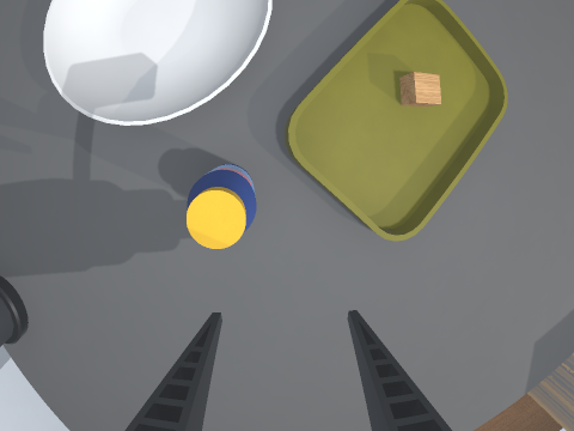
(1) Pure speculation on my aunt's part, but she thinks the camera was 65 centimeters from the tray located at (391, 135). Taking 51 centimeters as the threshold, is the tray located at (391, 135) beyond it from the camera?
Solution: no
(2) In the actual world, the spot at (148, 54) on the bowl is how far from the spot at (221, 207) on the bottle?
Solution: roughly 18 centimeters
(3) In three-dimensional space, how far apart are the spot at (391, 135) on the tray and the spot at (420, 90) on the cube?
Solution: roughly 5 centimeters
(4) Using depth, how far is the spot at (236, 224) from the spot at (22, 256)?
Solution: roughly 29 centimeters
